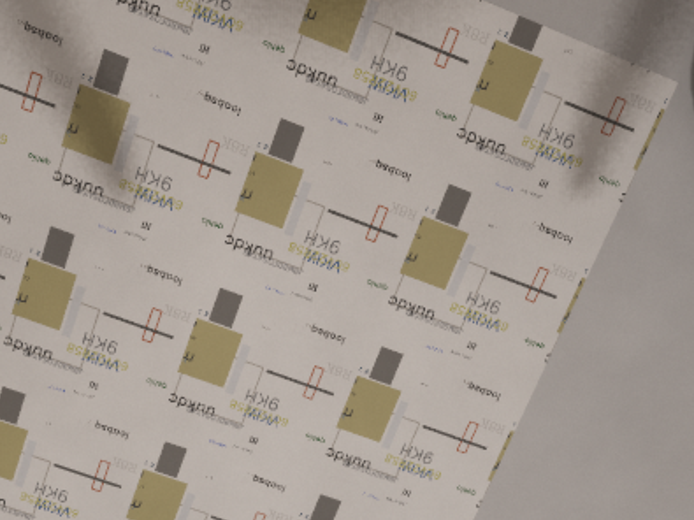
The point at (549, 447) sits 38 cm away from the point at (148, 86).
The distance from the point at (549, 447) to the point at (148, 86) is 38 cm.
